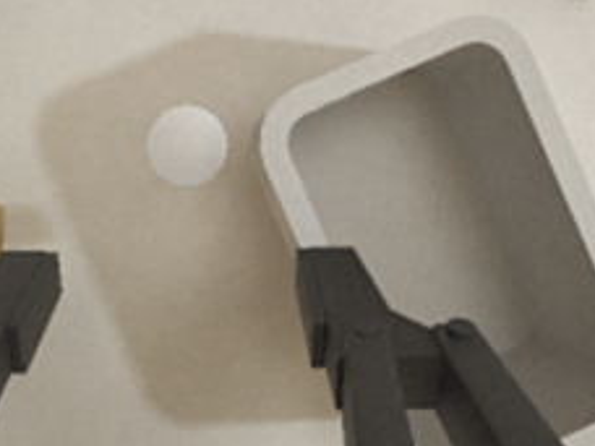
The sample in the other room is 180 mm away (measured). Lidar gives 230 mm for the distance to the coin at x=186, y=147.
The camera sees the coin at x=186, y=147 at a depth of 230 mm.
